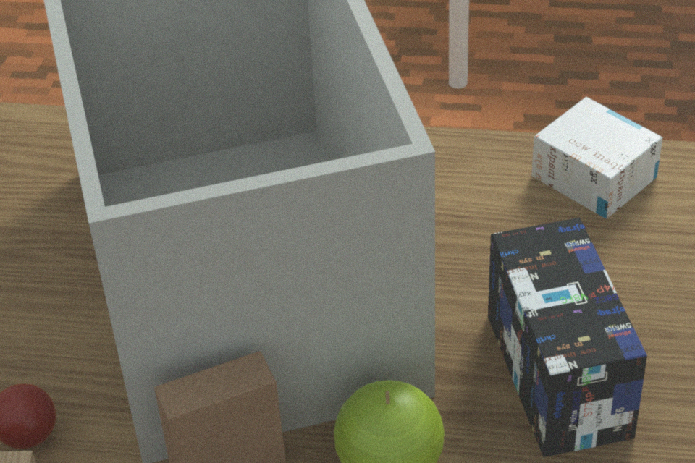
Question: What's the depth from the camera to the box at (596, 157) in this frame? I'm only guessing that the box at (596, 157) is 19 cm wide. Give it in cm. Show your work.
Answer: Real span ≈ 8.9 cm
Edge pixels: (546, 127), (646, 185)
Apparent span = √((646 − 546)² + (185 − 127)²) = 116 px
Focal length ≈ 1490 px
Depth = focal length × real span ÷ apparent span = 1490 × 8.9 ÷ 116 = 114.3 cm
